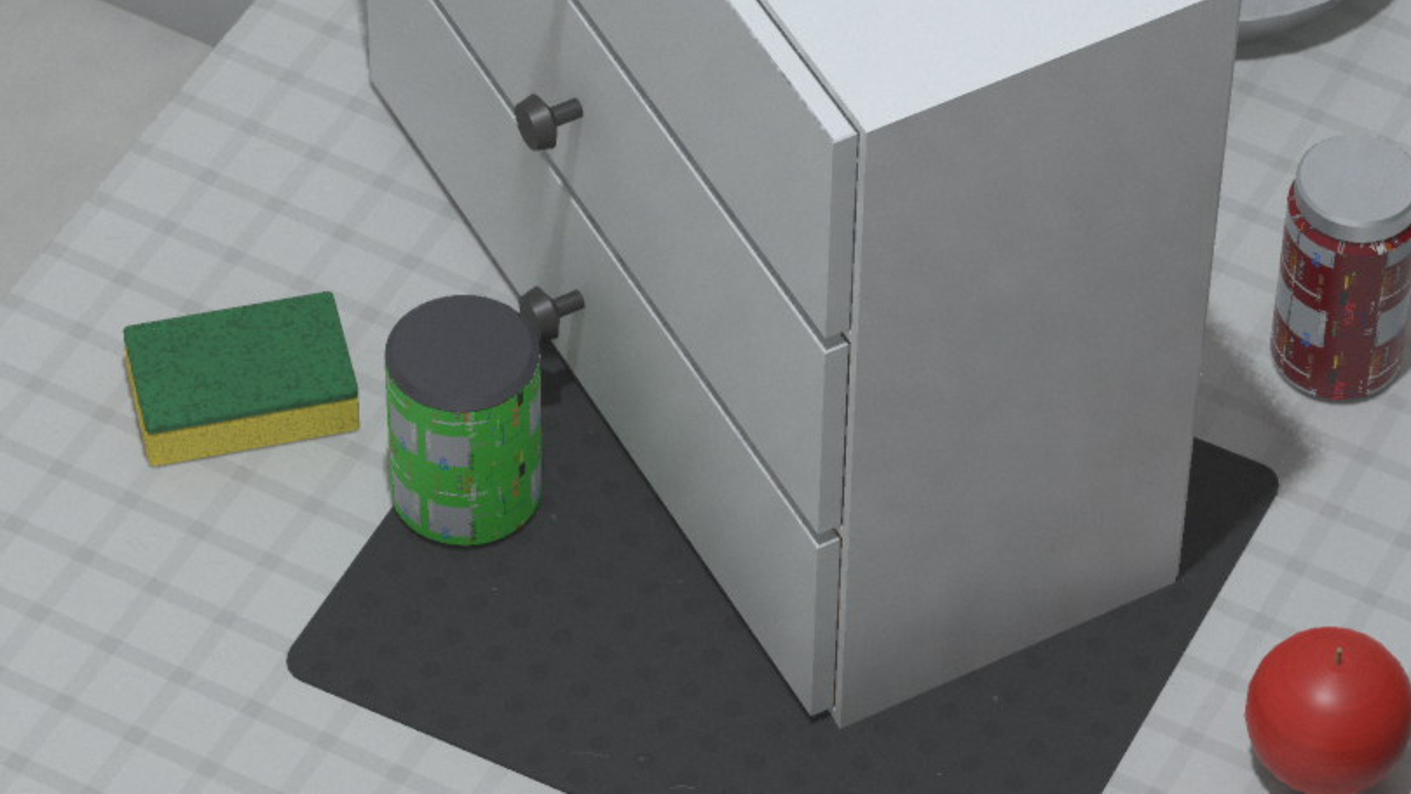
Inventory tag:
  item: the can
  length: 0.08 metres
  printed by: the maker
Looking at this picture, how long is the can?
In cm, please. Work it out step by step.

True size ≈ 8.0 cm, as given
Answer: 8.0 cm
